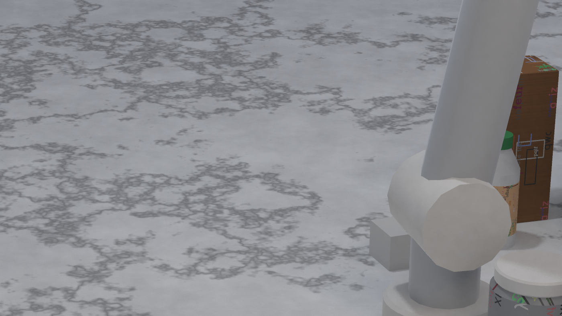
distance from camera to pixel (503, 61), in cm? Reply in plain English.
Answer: The camera is separated from pixel (503, 61) by 168 centimetres.
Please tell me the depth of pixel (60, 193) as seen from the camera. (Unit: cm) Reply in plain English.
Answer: In camera coordinates, pixel (60, 193) has a depth of 211 centimetres.
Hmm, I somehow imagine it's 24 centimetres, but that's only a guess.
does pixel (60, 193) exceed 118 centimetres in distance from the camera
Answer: yes
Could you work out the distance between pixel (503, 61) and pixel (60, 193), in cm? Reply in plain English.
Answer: Measured point to point, pixel (503, 61) and pixel (60, 193) are 65 centimetres apart.
